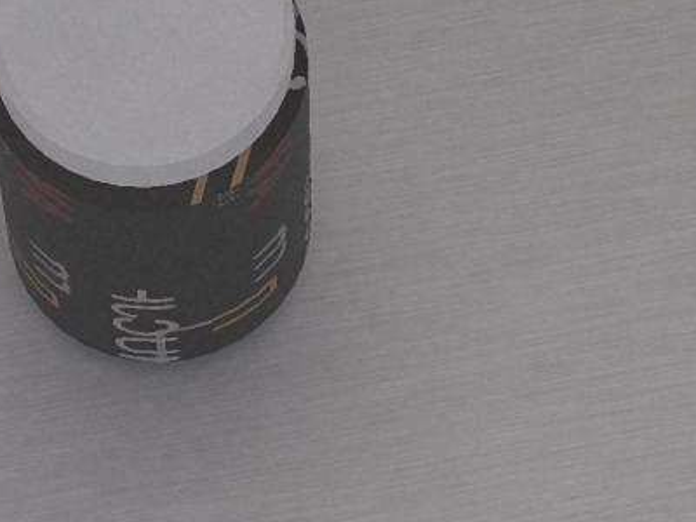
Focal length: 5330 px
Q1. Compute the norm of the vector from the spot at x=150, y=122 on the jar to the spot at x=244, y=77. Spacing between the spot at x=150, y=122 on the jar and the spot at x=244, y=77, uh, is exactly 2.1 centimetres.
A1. 2.1 centimetres

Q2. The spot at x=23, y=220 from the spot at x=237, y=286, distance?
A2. About 4.9 centimetres

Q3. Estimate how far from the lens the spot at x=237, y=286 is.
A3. About 112.9 centimetres

